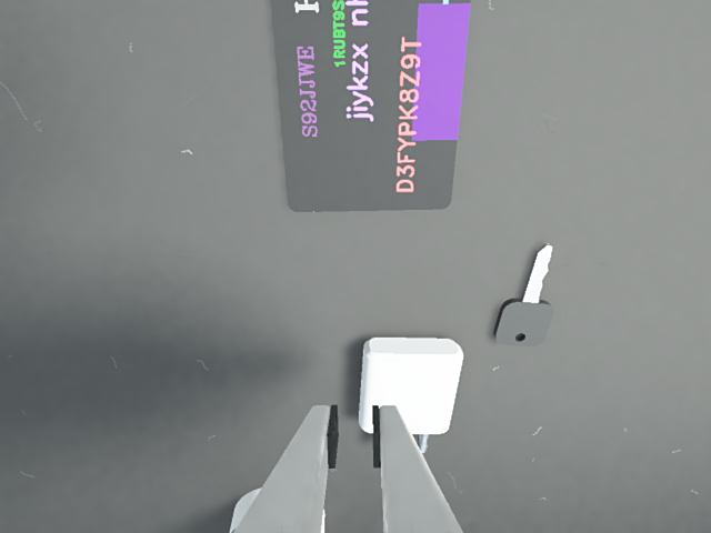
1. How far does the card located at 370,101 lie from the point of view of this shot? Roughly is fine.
The camera is separated from the card located at 370,101 by 13 centimetres.
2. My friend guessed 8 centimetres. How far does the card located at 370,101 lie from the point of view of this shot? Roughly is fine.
The range from the camera to the card located at 370,101 is 13 centimetres.
